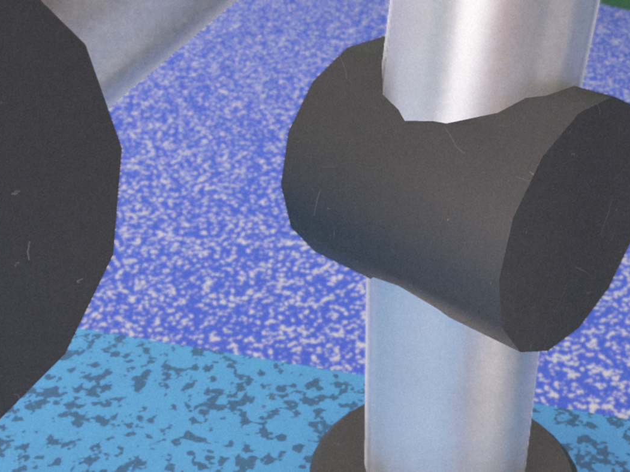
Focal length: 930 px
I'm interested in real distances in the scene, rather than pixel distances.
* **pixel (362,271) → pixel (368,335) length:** 0.034 meters.
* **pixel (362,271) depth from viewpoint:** 0.363 meters.
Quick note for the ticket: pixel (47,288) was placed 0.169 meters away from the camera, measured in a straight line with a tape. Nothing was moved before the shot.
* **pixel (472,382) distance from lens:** 0.355 meters.
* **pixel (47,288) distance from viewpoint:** 0.169 meters.
